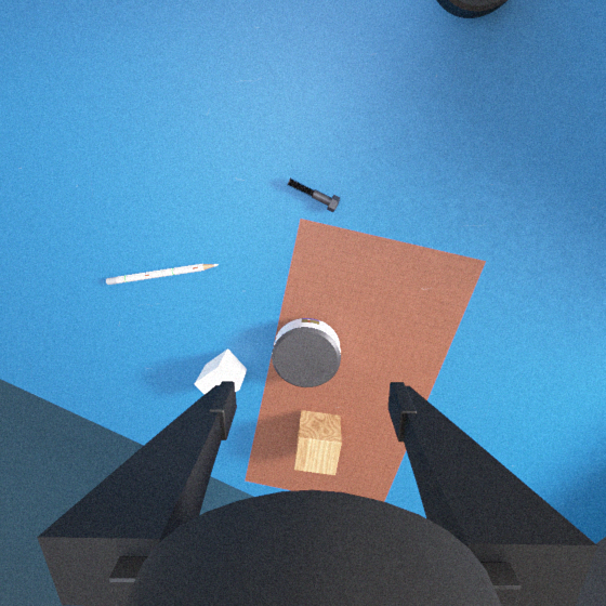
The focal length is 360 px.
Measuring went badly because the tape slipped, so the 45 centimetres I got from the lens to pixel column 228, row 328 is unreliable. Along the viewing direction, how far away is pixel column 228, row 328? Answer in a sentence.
The distance from the camera to pixel column 228, row 328 is 47 centimetres.
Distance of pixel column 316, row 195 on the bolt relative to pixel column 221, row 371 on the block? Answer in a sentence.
The direct distance between pixel column 221, row 371 on the block and pixel column 316, row 195 on the bolt works out to 24 centimetres.
